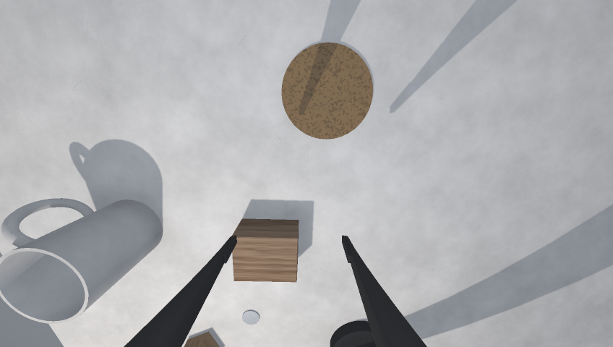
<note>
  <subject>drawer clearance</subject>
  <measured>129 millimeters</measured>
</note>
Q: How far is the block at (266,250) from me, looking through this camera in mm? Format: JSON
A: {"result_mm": 258}
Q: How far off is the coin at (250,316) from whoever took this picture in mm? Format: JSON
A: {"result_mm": 337}
